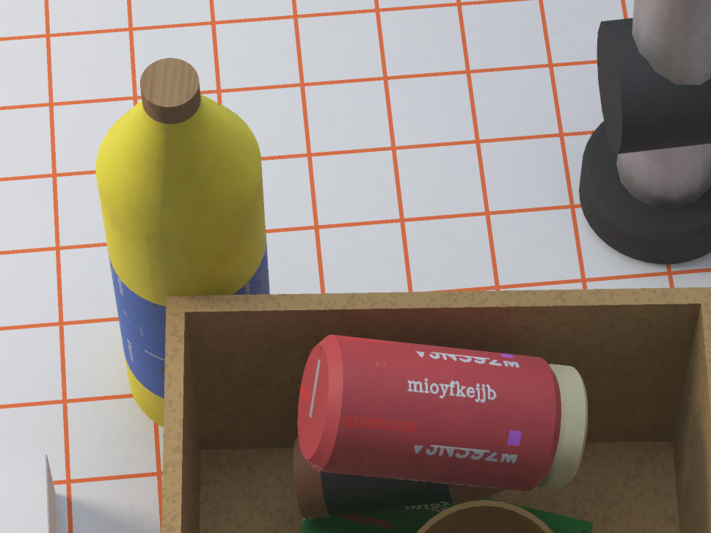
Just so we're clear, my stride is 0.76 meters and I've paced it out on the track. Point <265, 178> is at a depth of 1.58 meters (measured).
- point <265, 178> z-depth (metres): 1.58
